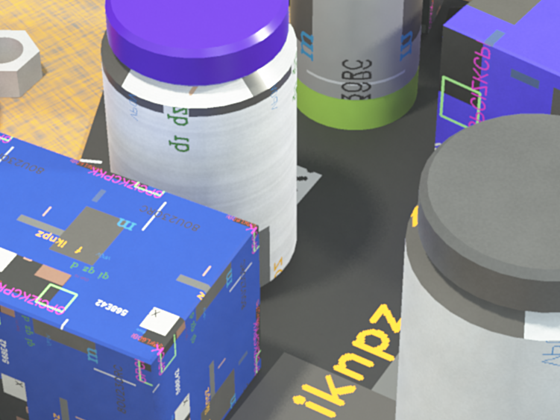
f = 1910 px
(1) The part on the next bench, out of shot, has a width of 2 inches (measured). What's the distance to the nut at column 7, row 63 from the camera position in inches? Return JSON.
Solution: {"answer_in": 29.3}
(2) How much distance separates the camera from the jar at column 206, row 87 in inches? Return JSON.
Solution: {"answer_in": 23.6}
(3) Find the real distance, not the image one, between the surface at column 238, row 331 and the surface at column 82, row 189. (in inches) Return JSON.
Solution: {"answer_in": 2.7}
